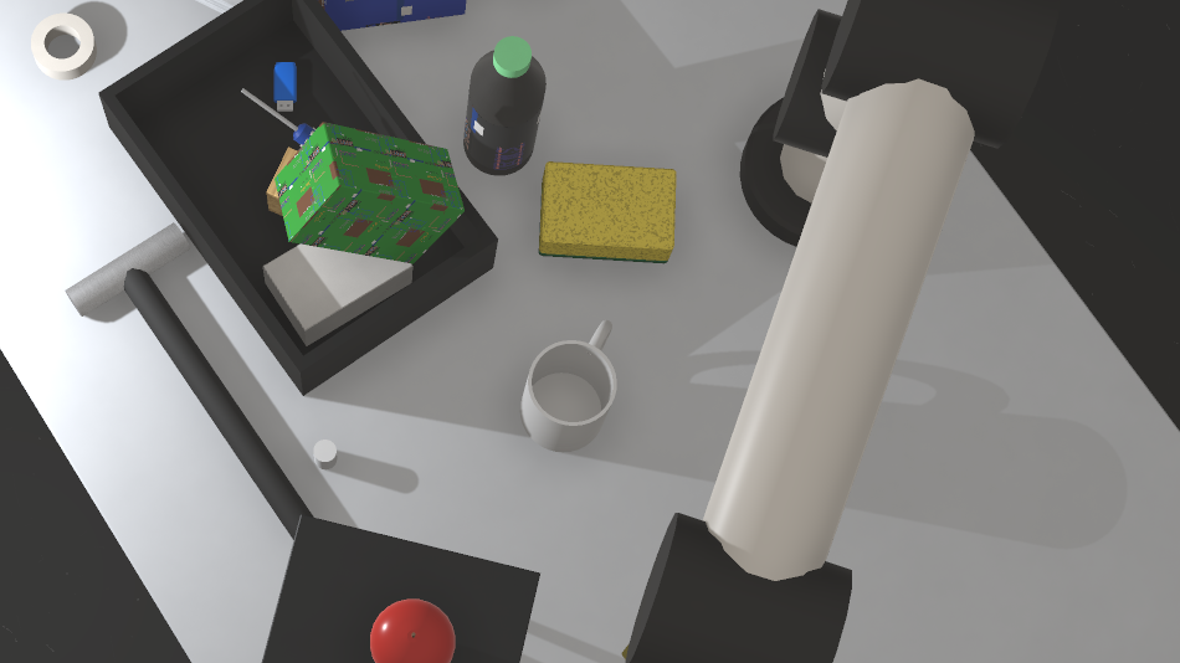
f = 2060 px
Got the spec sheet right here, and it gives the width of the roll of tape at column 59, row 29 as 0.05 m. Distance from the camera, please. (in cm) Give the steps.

True size = 5.0 cm (as stated)
Edge pixels: (35, 57), (92, 36)
Size in pixels = sqrt((92 - 35)**2 + (57 - 36)**2) = 61 px
Distance = focal length * true size / size in pixels = 2060 * 5.0 / 61 = 168.9 cm
